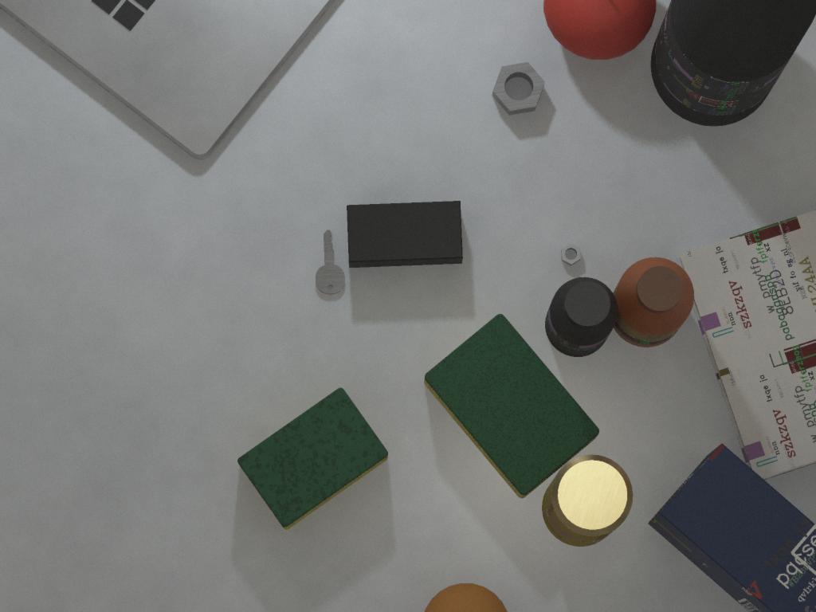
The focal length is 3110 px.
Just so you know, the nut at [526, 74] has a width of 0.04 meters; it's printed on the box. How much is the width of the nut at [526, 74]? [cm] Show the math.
Real size = 4.0 cm, as given
So the width is 4.0 cm.
